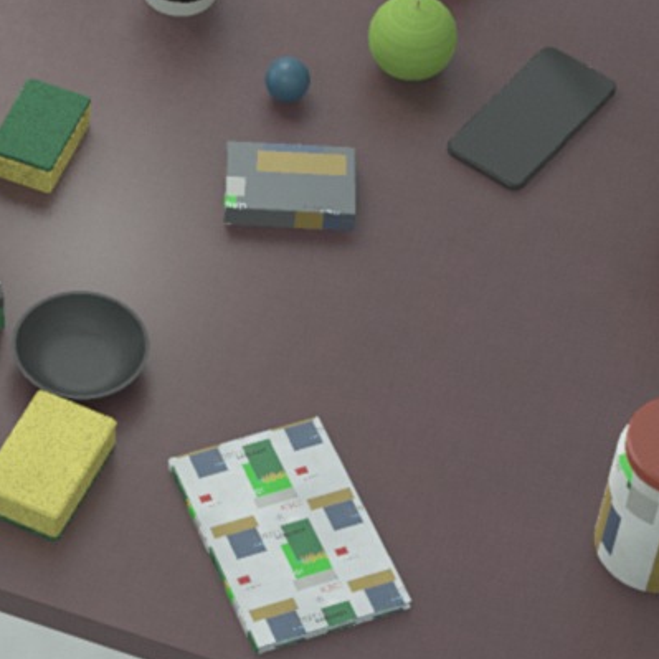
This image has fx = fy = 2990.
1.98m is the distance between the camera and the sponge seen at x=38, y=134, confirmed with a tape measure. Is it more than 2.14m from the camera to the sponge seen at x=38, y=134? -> No.
